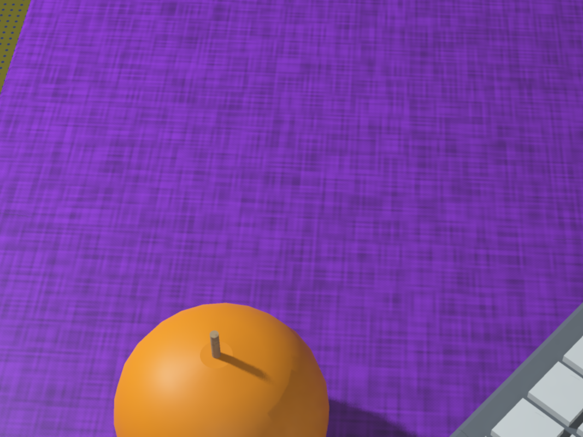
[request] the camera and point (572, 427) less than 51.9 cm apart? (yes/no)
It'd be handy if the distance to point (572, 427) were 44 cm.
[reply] Yes
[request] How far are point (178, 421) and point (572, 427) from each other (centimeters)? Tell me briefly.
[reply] The distance is about 12.7 cm.
